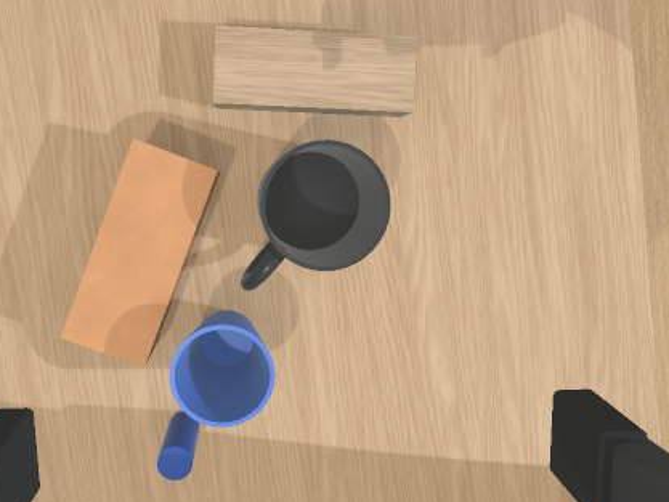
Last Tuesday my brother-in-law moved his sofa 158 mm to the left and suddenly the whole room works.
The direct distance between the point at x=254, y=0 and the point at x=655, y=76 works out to 999 mm.
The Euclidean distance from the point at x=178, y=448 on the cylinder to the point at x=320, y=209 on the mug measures 197 mm.
